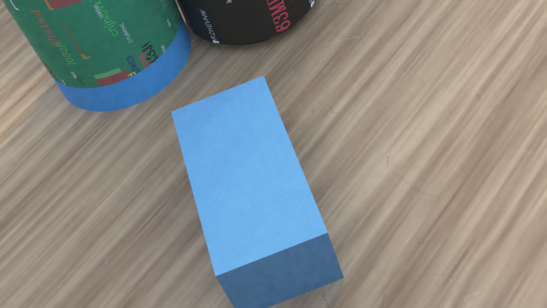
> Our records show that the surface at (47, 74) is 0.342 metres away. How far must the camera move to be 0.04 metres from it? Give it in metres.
0.302 metres
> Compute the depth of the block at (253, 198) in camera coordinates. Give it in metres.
0.236 metres
